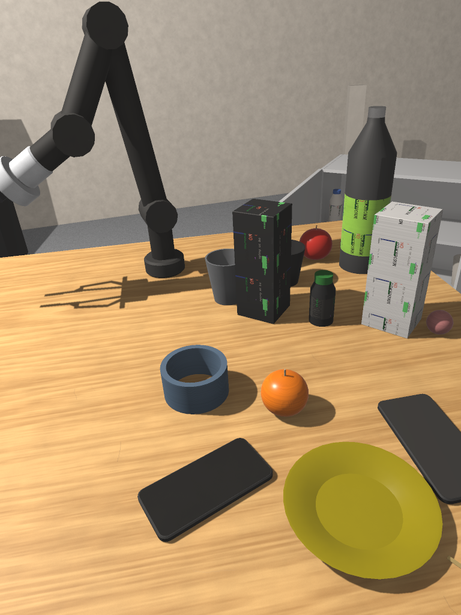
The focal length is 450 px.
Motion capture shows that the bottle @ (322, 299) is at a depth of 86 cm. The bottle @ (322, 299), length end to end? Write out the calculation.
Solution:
Depth = 86.0 cm (from the question)
Edge pixels: (321, 326), (323, 270)
Size in the image = sqrt((323 - 321)**2 + (326 - 270)**2) = 56 px
True size = depth * size in the image / focal length = 86.0 * 56 / 450 = 10.7 cm
